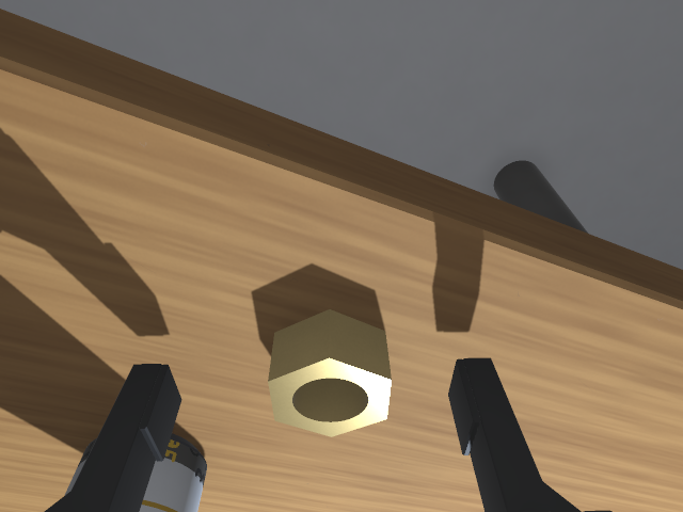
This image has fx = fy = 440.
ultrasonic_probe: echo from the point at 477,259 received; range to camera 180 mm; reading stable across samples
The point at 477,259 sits 180 mm from the camera.
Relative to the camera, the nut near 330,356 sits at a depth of 175 mm.
